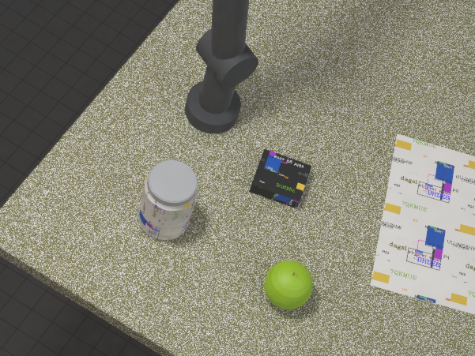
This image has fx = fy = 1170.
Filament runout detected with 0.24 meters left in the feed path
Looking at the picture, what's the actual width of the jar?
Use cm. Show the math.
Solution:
Distance ≈ 171.4 cm
Edge pixels: (142, 194), (194, 205)
Apparent size = √((194 - 142)² + (205 - 194)²) = 53 px
Real size = distance × apparent size / focal length = 171.4 × 53 / 1170 = 7.8 cm
